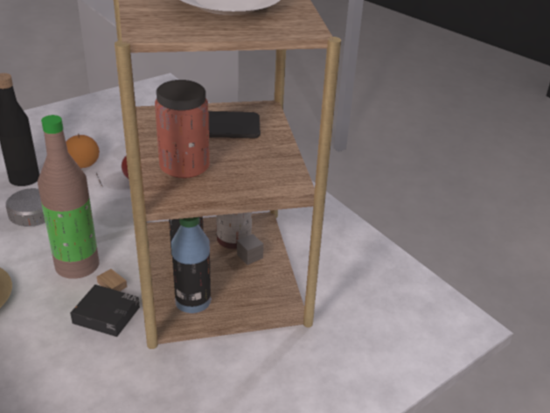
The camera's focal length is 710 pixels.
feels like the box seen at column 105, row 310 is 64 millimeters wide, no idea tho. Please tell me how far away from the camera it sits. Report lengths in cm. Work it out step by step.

True size ≈ 9.1 cm
Edge pixels: (79, 302), (131, 318)
Apparent size = √((131 − 79)² + (318 − 302)²) = 54 px
Distance = focal length × true size / apparent size = 710 × 9.1 / 54 = 119.6 cm
